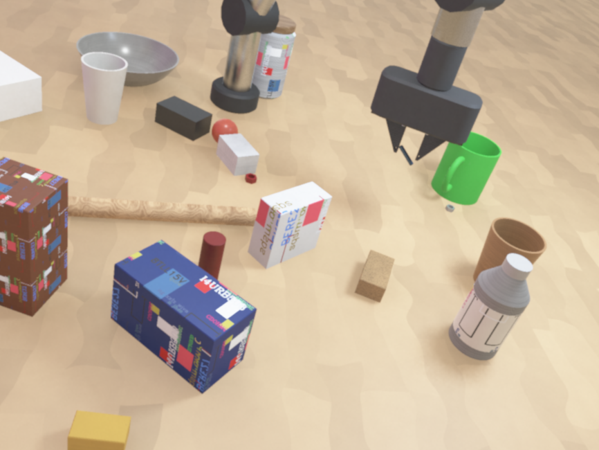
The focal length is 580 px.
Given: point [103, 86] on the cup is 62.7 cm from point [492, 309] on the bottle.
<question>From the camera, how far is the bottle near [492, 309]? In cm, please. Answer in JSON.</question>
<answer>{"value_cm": 64.2}</answer>
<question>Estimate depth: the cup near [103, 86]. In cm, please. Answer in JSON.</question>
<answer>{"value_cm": 85.9}</answer>
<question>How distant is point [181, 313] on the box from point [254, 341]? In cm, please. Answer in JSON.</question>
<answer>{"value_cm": 12.2}</answer>
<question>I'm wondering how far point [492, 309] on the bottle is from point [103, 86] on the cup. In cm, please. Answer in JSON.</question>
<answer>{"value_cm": 62.7}</answer>
